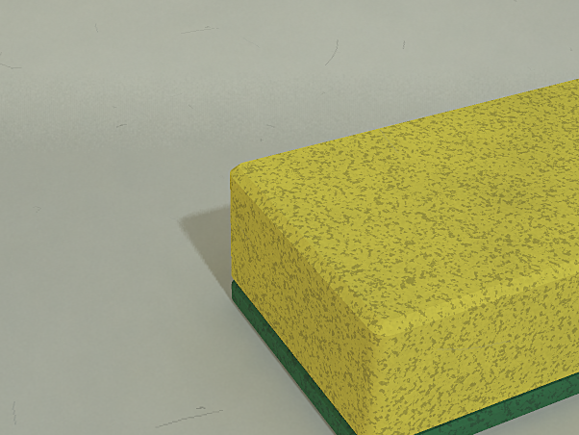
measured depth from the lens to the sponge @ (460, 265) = 9.1 inches
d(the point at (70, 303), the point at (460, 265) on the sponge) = 4.1 inches
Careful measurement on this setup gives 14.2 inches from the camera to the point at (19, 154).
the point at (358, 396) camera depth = 9.5 inches
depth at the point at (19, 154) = 14.2 inches
